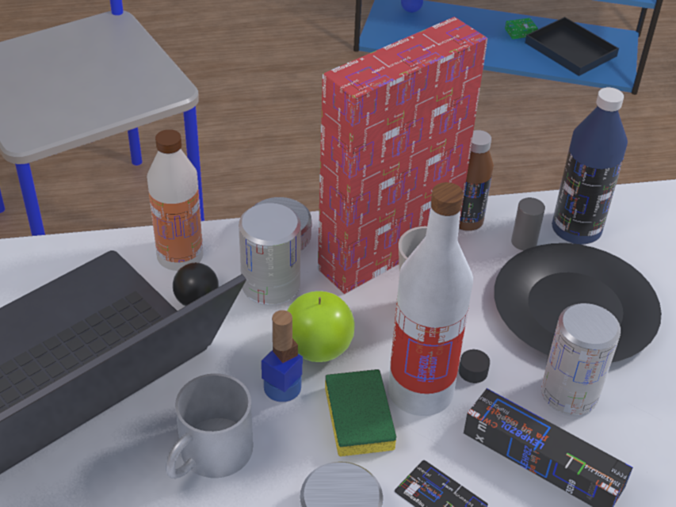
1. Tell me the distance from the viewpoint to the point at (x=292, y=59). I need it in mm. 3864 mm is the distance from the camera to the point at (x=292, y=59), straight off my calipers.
3864
